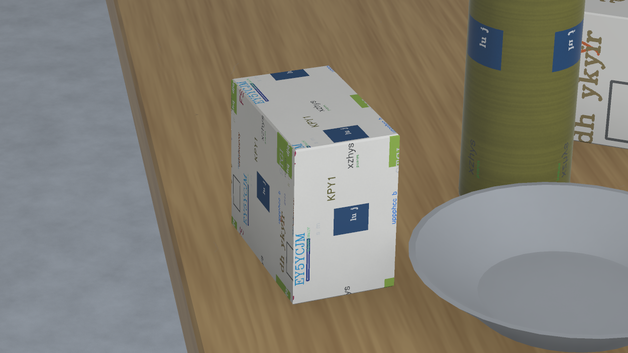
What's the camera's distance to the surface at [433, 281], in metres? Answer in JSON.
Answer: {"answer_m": 0.811}
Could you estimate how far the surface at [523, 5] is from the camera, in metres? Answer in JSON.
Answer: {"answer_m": 0.853}
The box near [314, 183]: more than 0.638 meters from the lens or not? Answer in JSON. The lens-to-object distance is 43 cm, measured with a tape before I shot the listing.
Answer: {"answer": false}
